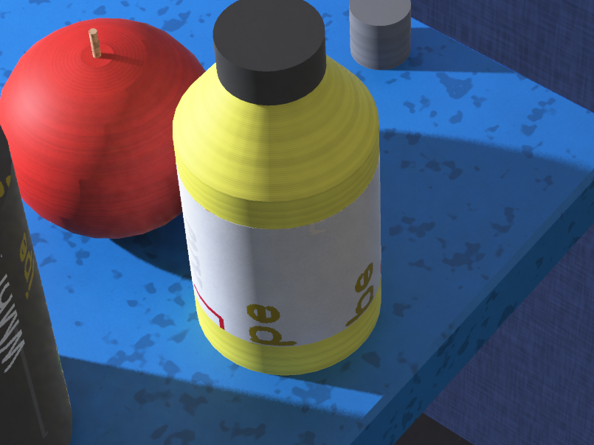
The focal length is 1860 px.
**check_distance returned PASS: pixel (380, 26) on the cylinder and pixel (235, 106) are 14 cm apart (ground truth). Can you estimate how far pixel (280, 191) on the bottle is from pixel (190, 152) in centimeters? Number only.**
2.8

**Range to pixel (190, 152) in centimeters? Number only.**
49.8

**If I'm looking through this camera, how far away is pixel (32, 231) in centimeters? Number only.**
59.1

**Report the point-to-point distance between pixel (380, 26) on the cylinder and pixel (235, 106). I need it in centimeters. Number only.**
14

